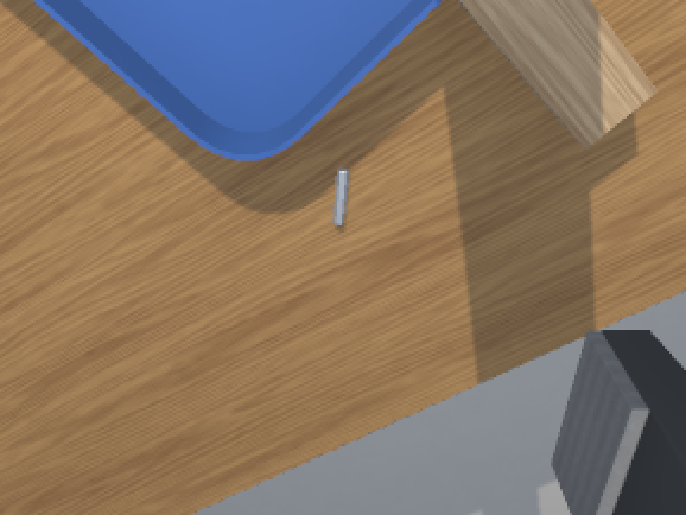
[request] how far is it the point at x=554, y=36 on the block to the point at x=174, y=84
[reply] 8.2in
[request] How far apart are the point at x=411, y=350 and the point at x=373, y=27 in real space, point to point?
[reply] 9.1in
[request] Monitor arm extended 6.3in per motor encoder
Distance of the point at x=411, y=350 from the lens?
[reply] 19.5in
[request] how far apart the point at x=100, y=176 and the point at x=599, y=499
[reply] 15.6in
